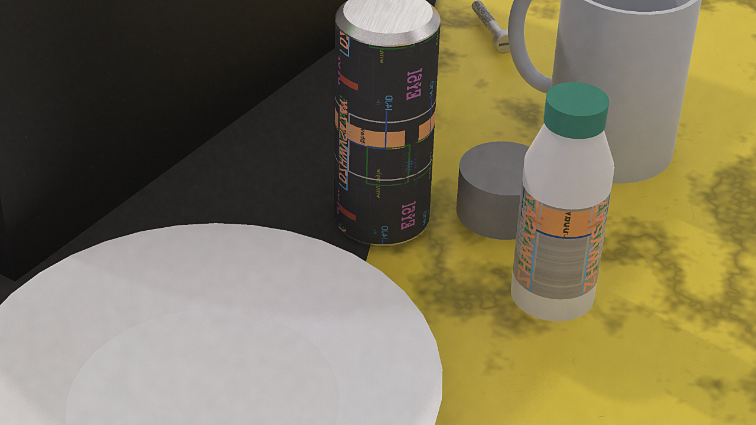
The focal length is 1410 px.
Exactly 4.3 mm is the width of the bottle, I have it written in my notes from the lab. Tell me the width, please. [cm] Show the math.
4.3 mm can't be right, so I'll go by the picture.
Distance from the camera ≈ 69.5 cm
Edge pixels: (520, 196), (608, 207)
Size in pixels = sqrt((608 - 520)^2 + (207 - 196)^2) = 89 px
True size = distance from the camera * size in pixels / focal length = 69.5 * 89 / 1410 = 4.4 cm
